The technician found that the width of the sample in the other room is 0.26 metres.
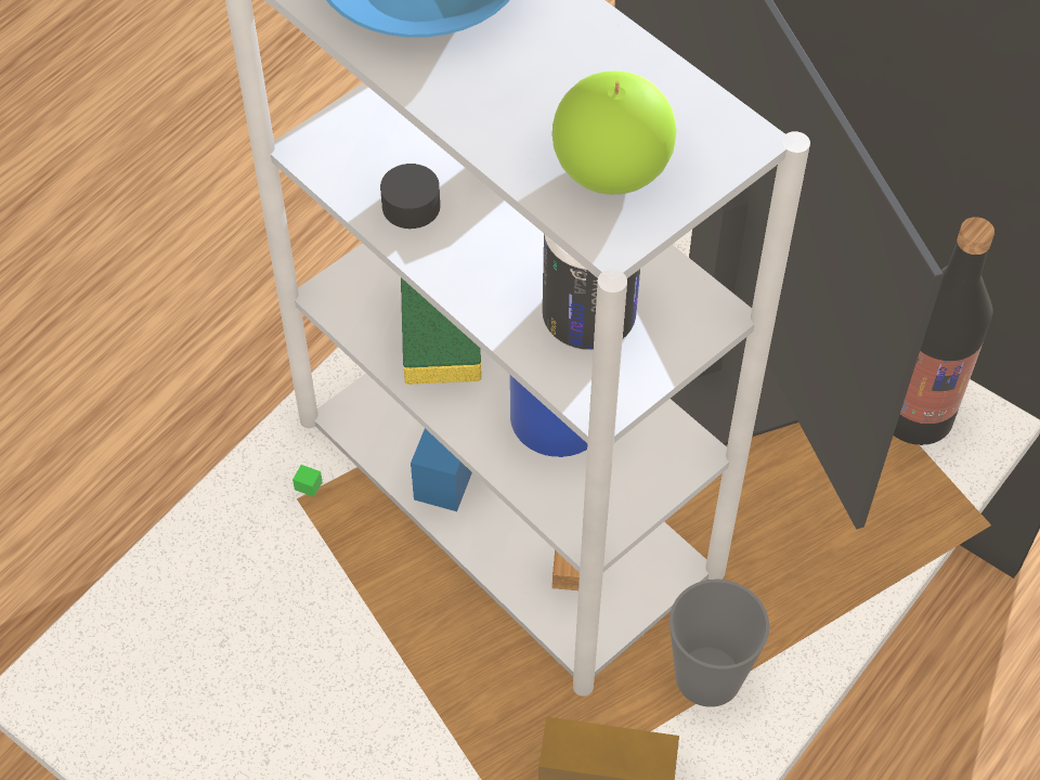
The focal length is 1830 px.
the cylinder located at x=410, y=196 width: 0.05 metres
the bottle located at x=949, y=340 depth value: 1.73 metres
